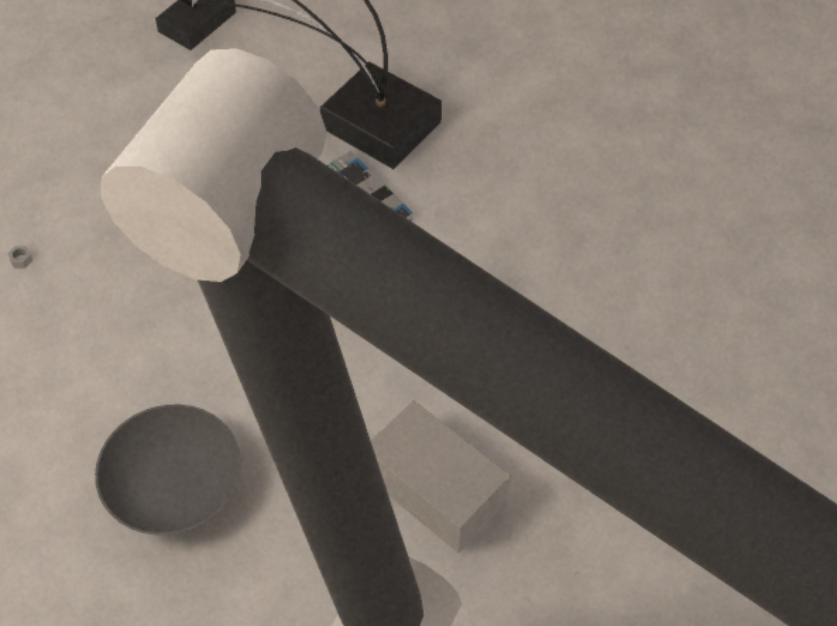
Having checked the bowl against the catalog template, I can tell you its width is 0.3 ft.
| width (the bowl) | 0.3 ft. |
